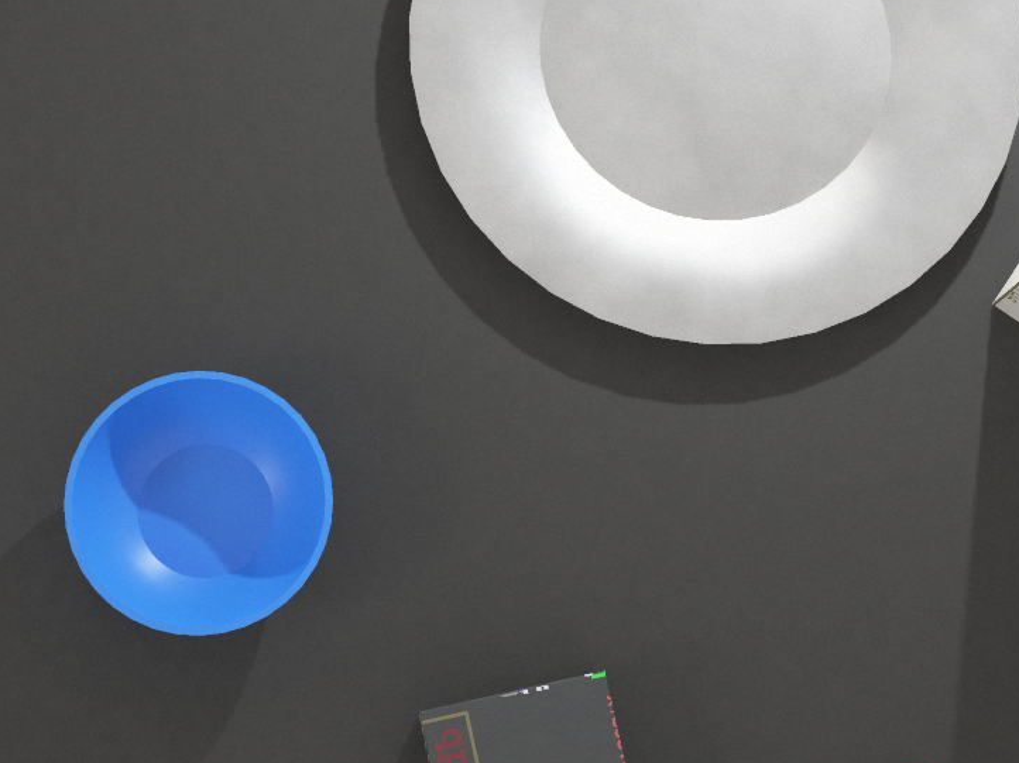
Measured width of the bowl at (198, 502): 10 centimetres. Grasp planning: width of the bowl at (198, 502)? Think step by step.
Real span = 10.0 cm, as given
No estimate is needed, so the answer is 10.0 cm.
